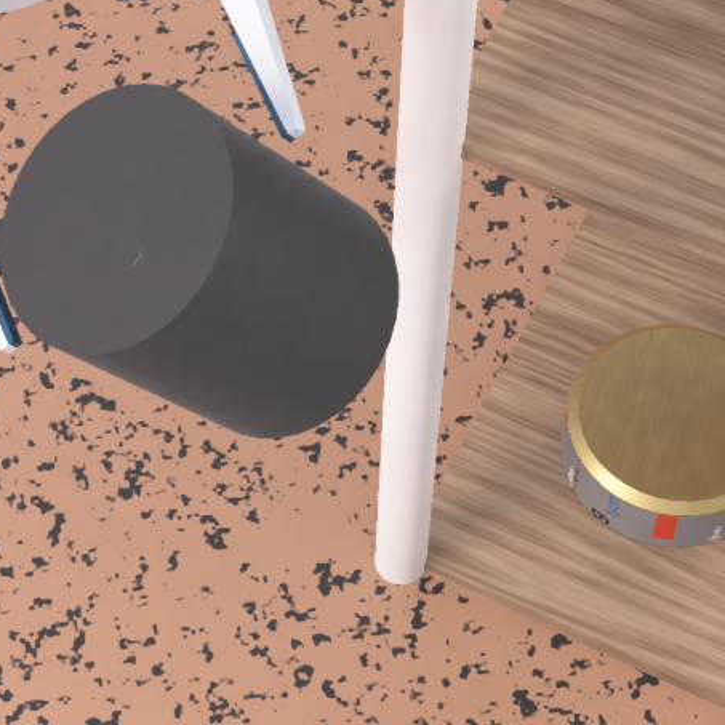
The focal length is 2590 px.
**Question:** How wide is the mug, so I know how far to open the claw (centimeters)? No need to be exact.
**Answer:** 7

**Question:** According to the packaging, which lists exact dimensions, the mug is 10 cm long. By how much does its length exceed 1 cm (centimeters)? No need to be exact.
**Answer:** 9

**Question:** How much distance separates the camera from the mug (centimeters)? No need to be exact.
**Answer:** 58

